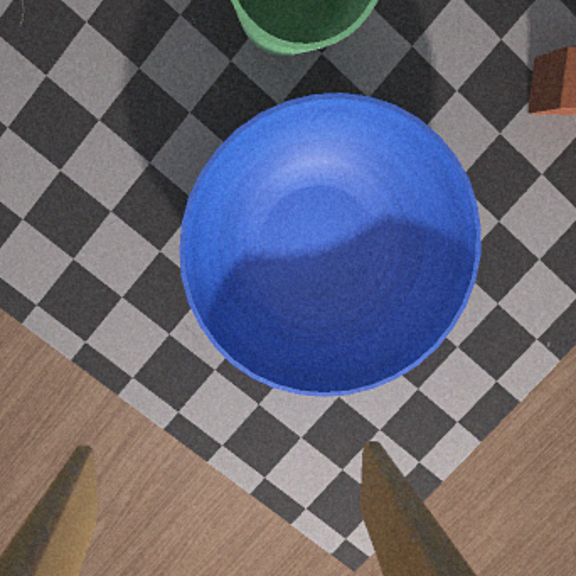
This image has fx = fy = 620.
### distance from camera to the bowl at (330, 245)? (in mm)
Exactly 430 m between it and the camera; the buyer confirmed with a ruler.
430 m can't be right. It looks like about 430 mm.

